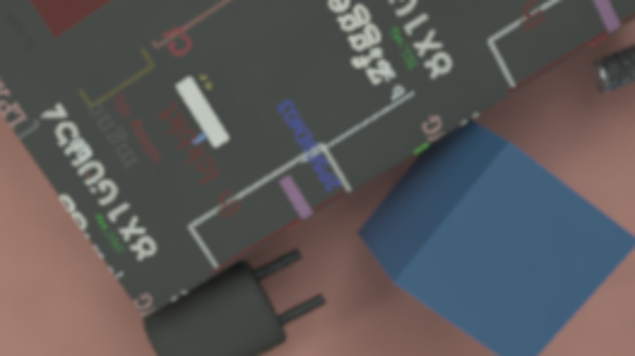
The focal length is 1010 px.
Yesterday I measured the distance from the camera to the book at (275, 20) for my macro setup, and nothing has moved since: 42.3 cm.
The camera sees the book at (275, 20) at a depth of 42.3 cm.
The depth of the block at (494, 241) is 43.2 cm.
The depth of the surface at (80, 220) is 42.8 cm.
